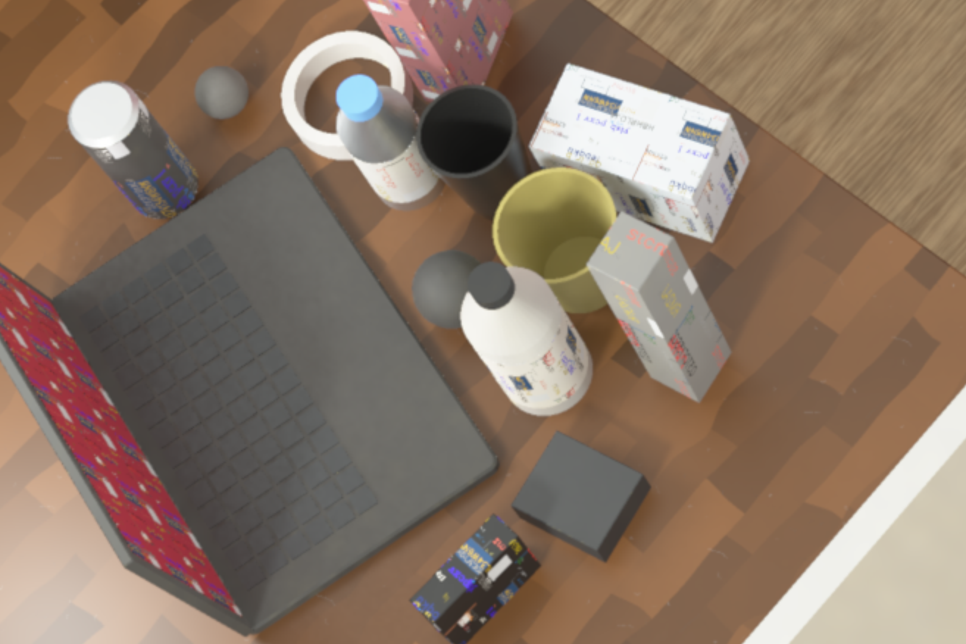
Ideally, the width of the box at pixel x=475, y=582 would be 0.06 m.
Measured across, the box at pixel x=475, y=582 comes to 0.08 m.
